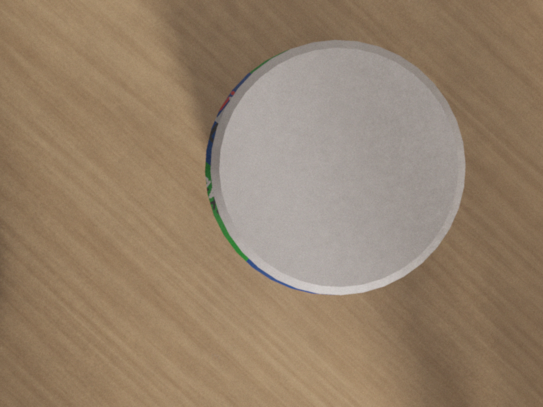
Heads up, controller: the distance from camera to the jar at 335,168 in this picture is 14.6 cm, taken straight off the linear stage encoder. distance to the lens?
14.6 cm.
